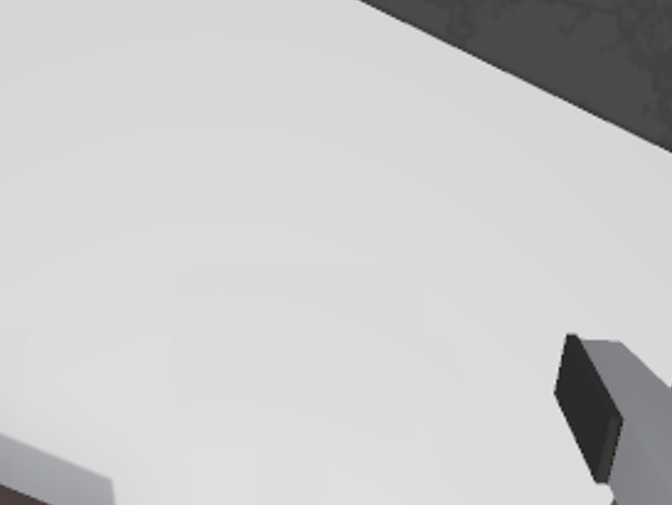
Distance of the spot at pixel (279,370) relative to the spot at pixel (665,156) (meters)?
0.163 m.
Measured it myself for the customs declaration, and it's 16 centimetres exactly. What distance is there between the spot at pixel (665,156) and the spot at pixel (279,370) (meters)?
0.16 m.
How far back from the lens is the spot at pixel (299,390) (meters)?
0.361 m.
